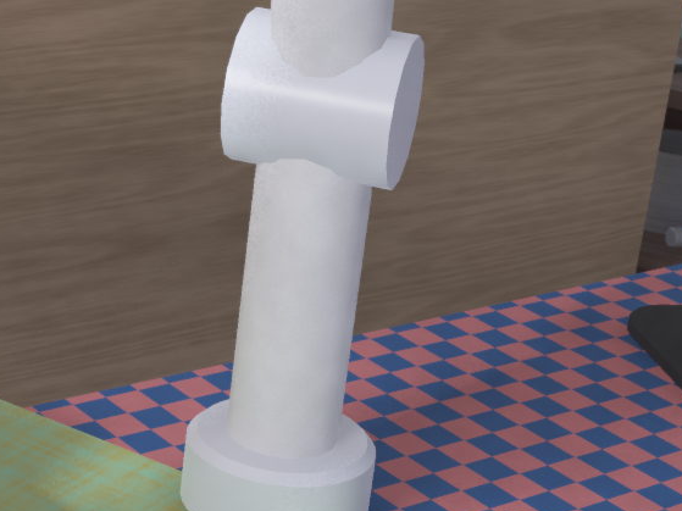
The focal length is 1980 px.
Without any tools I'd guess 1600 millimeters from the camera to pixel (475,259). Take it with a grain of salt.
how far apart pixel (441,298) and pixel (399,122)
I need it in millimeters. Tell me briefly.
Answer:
The vector from pixel (441,298) to pixel (399,122) has a length of 820 millimeters.
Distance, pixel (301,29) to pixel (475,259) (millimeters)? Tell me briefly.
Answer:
Going straight from pixel (301,29) to pixel (475,259) covers 858 millimeters.
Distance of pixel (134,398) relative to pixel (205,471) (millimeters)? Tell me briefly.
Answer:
In the real scene, pixel (205,471) and pixel (134,398) are separated by 127 millimeters, point to point.
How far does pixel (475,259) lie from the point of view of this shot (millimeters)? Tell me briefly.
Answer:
Relative to the camera, pixel (475,259) sits at a depth of 1579 millimeters.
